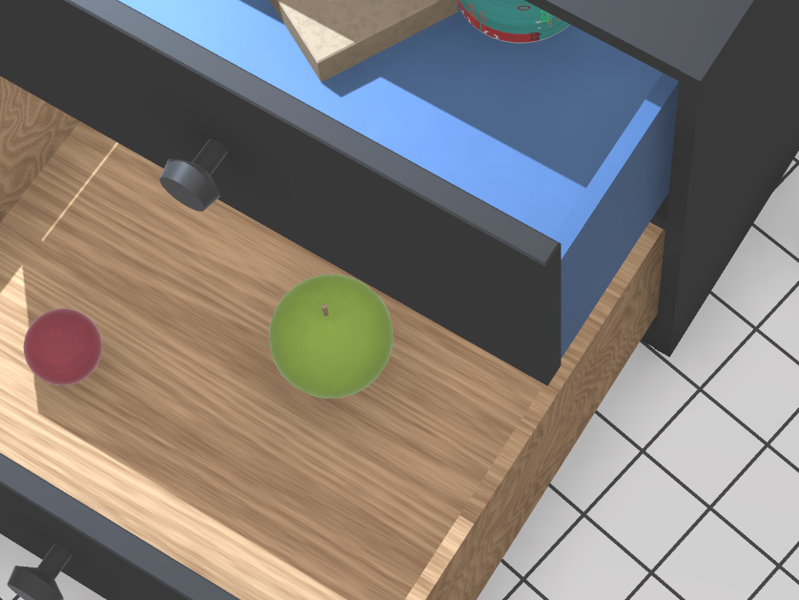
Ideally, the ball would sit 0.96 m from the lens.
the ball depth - 1.18 m
